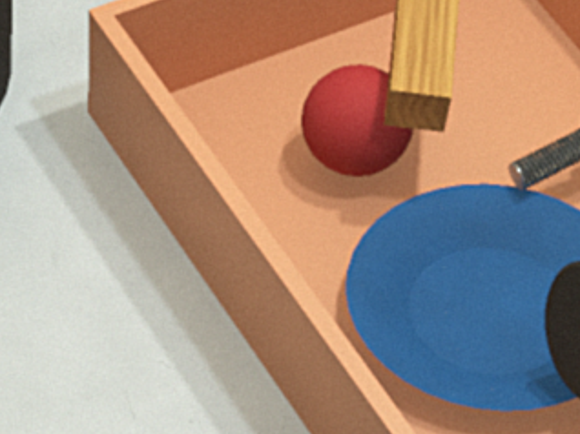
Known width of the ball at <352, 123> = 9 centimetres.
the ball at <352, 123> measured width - 9 centimetres
